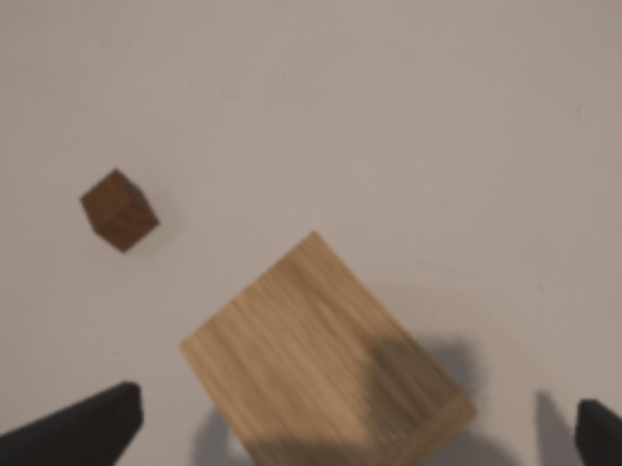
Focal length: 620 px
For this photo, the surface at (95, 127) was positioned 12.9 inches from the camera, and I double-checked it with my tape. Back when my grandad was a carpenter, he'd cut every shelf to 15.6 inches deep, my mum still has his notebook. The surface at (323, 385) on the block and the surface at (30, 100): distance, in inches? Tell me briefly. 11.3 inches
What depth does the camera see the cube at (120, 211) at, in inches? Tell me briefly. Depth: 10.3 inches.
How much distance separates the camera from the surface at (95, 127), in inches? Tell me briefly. No need to estimate: it's 12.9 inches.
